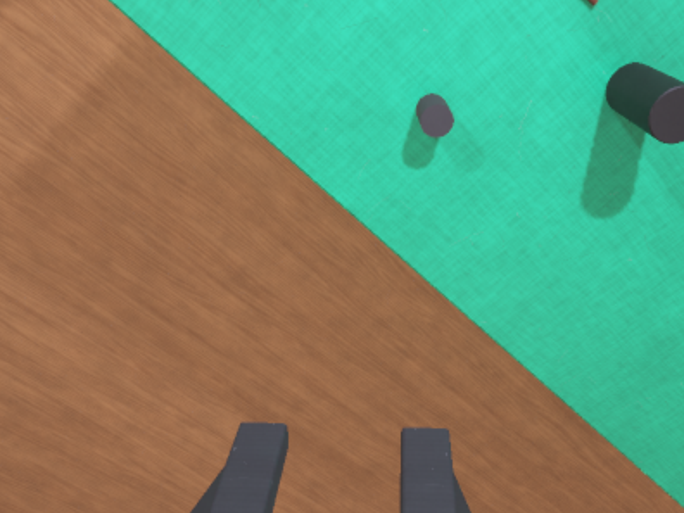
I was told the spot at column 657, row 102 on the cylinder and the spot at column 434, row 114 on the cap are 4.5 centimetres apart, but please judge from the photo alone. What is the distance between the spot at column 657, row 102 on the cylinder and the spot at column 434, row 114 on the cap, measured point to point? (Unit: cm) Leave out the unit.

12.2

